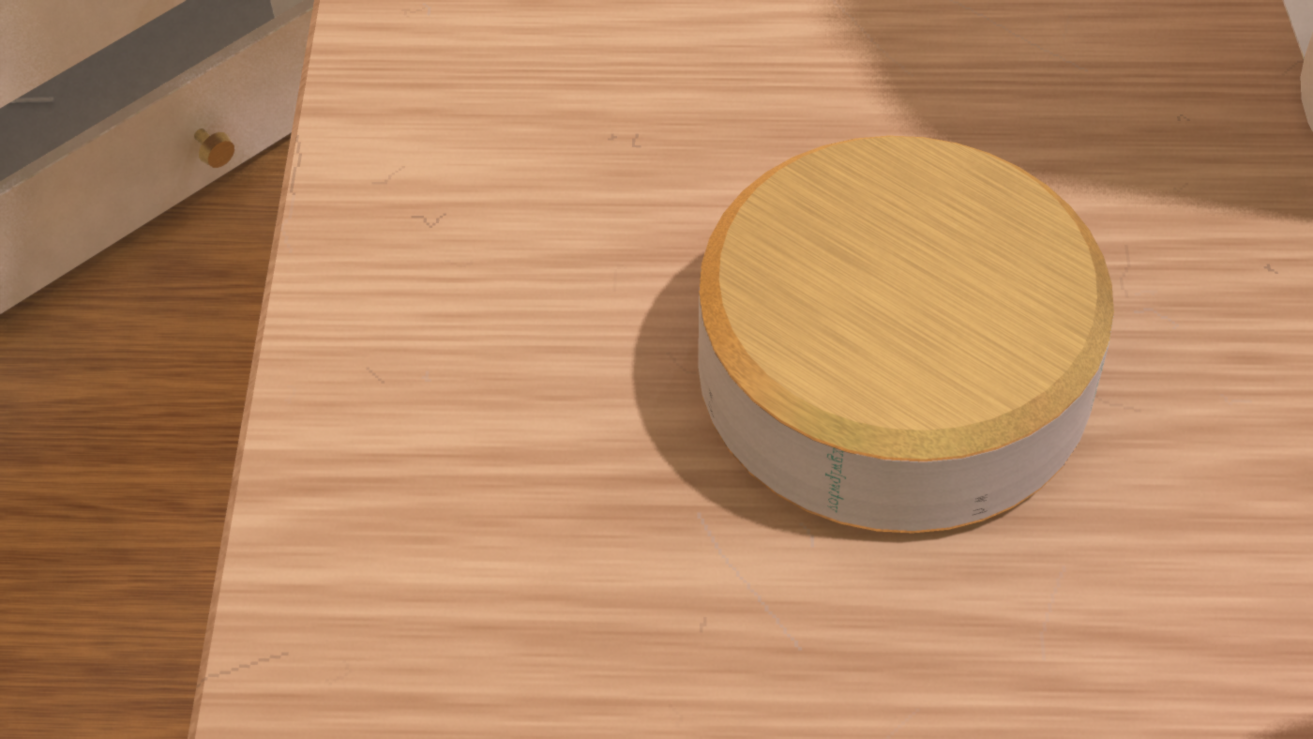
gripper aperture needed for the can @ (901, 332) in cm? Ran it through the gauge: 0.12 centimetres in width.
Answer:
I think there's been a mix-up: it looks like 8.3 centimetres, not 0.12 centimetres.
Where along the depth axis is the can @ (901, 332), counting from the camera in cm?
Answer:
Roughly 42.2 centimetres from the viewpoint.
